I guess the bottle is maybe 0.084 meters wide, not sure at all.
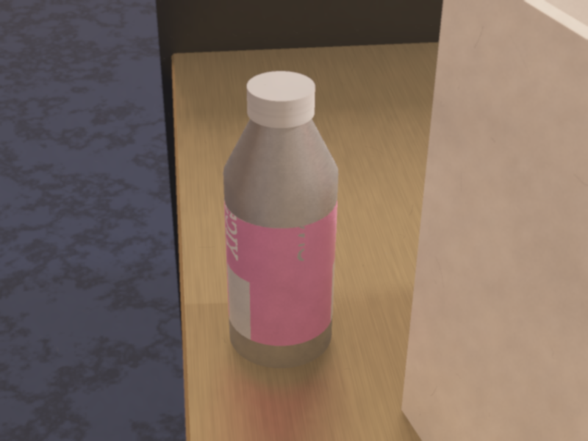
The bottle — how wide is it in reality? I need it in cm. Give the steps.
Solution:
Distance from the camera ≈ 43.5 cm
Endpoints: (225, 219), (336, 219)
Span in pixels = 336 − 225 = 111 px
Focal length ≈ 930 px
True span = distance from the camera × span in pixels / focal length = 43.5 × 111 / 930 = 5.2 cm
